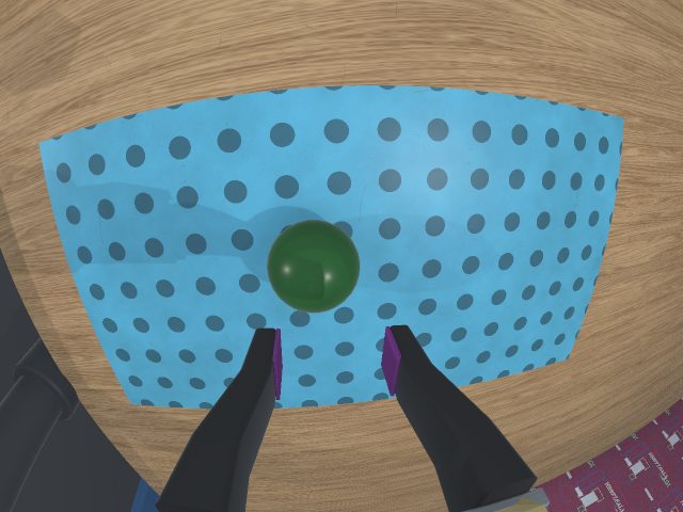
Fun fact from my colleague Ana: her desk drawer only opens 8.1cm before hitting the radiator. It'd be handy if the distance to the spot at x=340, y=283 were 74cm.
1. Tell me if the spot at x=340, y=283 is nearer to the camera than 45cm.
Yep
